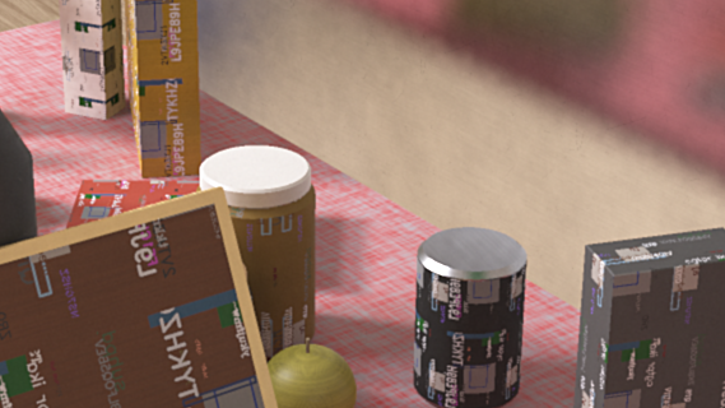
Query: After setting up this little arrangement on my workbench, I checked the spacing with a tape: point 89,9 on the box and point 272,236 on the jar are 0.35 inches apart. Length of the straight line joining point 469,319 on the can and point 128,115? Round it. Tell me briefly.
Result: Just about 24 inches.
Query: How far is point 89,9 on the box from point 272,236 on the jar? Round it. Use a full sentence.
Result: Roughly 19 inches. The 0.35 inches figure must have the wrong number or unit.
